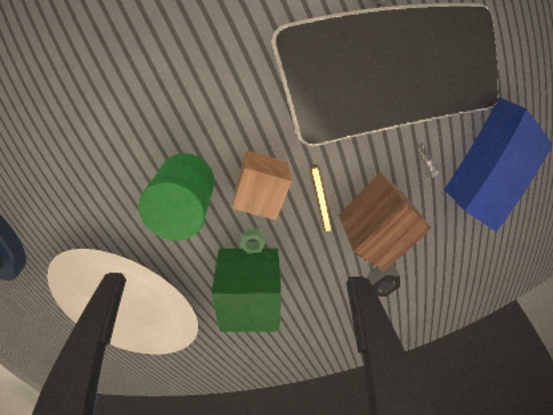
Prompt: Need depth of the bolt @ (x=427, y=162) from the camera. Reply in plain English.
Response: The bolt @ (x=427, y=162) sits 17.6 cm from the camera.

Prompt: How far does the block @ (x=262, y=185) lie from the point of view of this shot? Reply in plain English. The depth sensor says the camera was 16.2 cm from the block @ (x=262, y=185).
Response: The camera is separated from the block @ (x=262, y=185) by 16.2 cm.

